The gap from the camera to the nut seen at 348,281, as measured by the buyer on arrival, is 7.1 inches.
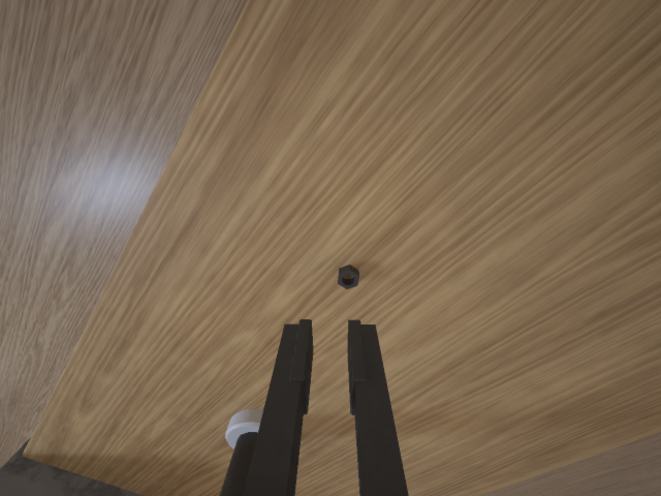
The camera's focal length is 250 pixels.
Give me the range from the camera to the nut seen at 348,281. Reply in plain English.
Based on your figure, 7.1 inches.
